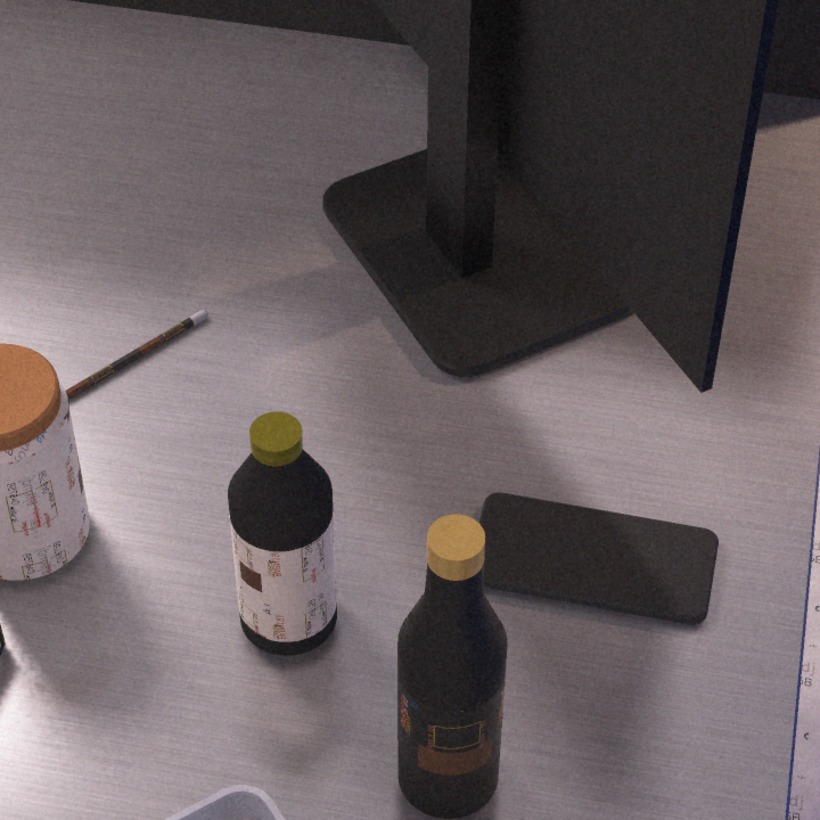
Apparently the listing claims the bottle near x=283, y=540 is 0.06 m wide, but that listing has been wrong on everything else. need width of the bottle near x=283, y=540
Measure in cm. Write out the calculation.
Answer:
Depth: about 120.2 cm
Endpoints: (231, 536), (332, 530)
Size in pixels = sqrt((332 - 231)^2 + (536 - 530)^2) = 101 px
Focal length: about 2040 px
Real size = depth * size in pixels / focal length = 120.2 * 101 / 2040 = 6.0 cm
